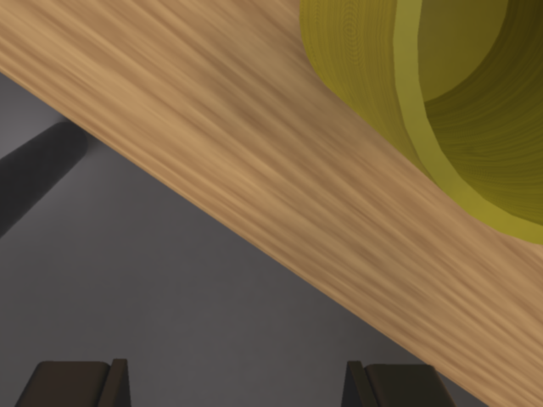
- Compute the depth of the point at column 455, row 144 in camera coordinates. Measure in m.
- around 0.115 m
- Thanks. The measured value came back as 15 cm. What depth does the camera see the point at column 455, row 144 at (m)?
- 0.15 m
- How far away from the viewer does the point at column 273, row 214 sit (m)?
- around 0.228 m
